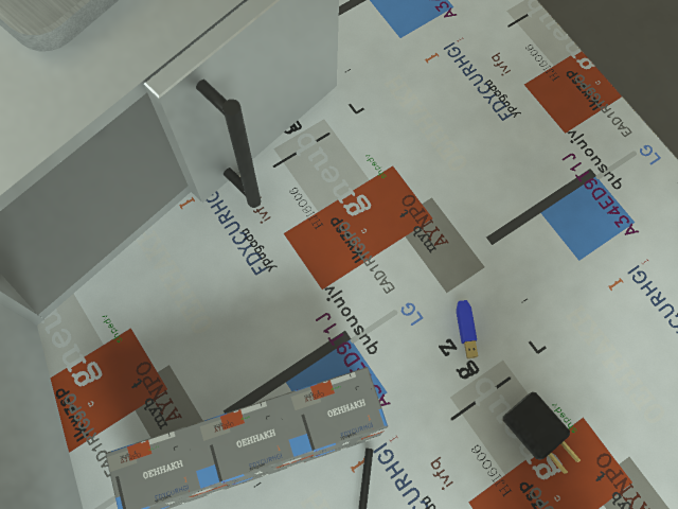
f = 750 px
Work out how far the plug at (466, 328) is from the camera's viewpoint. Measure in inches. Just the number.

22

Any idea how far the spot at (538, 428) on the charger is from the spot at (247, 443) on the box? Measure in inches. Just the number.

8.3

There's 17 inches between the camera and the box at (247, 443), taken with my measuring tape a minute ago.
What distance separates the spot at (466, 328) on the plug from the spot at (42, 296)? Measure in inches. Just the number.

11.9

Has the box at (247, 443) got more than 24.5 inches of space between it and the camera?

No.

